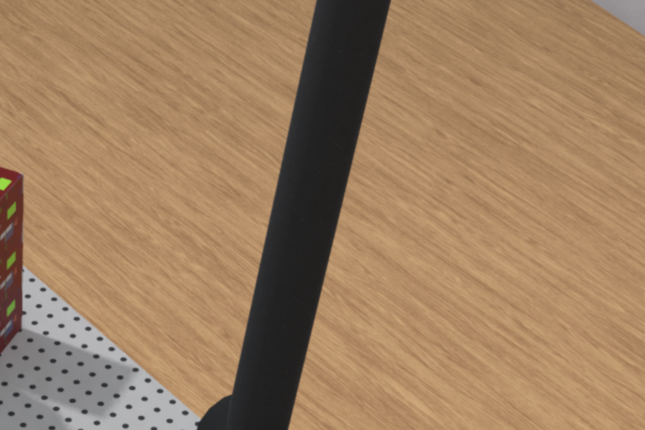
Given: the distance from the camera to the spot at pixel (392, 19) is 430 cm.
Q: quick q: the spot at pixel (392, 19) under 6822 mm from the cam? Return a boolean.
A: true
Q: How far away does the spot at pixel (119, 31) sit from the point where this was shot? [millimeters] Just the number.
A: 4126
